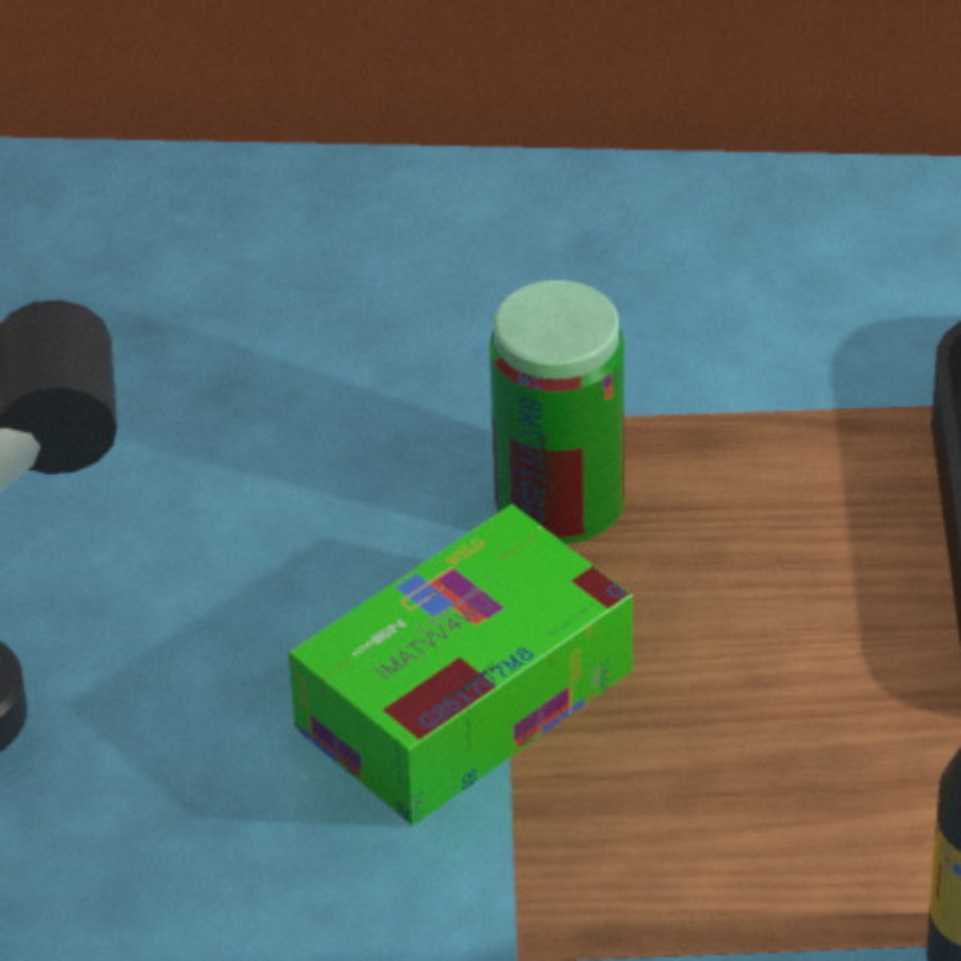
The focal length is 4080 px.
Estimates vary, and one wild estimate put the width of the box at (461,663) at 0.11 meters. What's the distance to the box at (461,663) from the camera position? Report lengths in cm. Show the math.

Real size ≈ 12.1 cm
Opposite edges: (403, 576), (523, 746)
Size in pixels = √((523 - 403)² + (746 - 576)²) = 208 px
Depth = focal length · real size / size in pixels = 4080 · 12.1 / 208 = 237.3 cm
